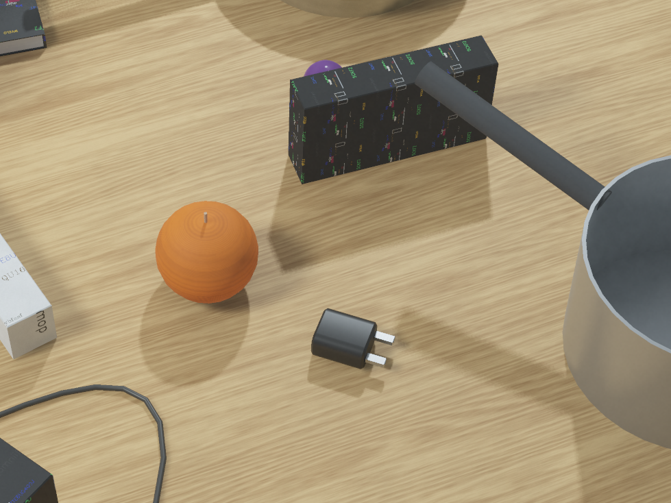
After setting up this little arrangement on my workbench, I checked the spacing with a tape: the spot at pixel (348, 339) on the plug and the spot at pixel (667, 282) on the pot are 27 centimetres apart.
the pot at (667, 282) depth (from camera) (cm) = 129
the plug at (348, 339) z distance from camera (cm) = 122
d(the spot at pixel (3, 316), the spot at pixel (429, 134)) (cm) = 39
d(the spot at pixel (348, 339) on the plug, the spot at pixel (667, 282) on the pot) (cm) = 27
